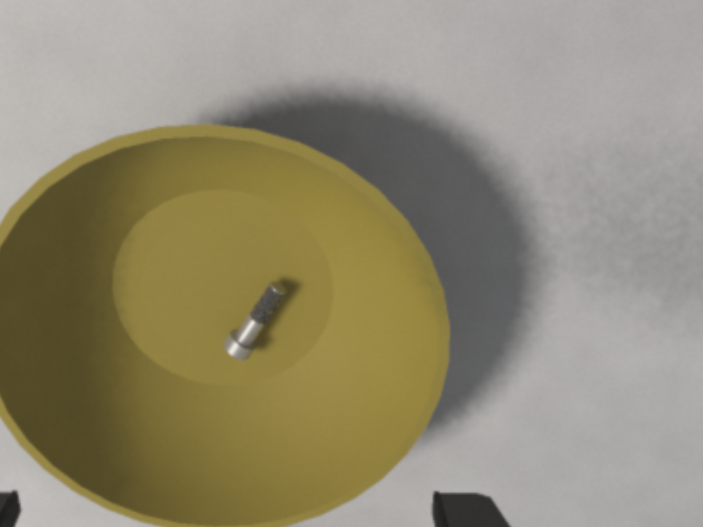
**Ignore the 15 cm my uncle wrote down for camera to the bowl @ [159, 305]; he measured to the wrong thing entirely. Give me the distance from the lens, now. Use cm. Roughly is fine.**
~25 cm.

